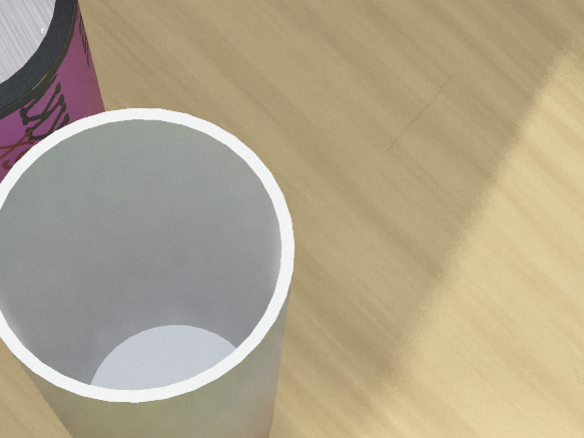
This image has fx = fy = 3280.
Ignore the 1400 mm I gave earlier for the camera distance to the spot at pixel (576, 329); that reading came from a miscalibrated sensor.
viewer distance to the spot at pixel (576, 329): 892 mm
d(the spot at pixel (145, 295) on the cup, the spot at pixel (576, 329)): 118 mm
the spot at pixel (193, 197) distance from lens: 829 mm
